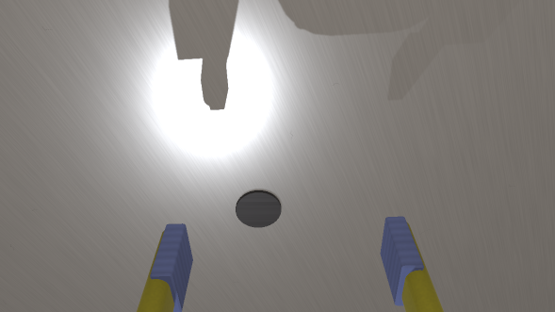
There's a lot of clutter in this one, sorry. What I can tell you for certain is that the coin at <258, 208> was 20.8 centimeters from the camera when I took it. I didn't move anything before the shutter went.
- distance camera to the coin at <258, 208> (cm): 20.8
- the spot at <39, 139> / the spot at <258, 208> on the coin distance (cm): 10.5
